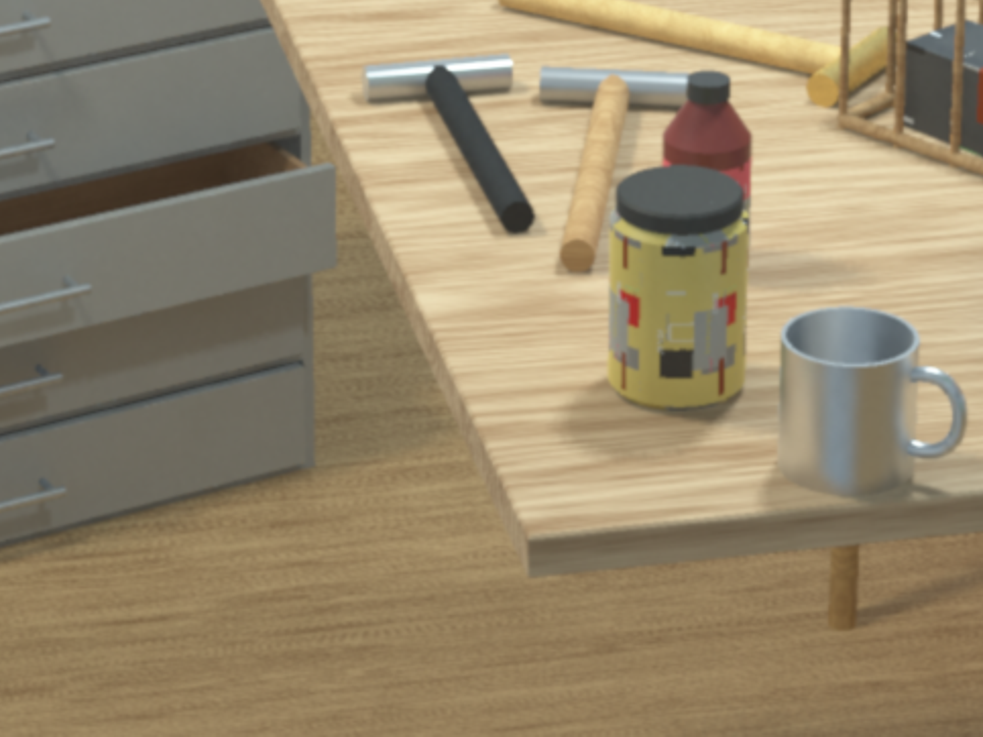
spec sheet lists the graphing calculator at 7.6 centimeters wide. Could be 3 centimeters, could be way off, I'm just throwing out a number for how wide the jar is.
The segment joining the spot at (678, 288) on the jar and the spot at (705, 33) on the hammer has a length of 62 centimeters.
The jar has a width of 9 centimeters.
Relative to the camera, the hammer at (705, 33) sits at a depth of 363 centimeters.
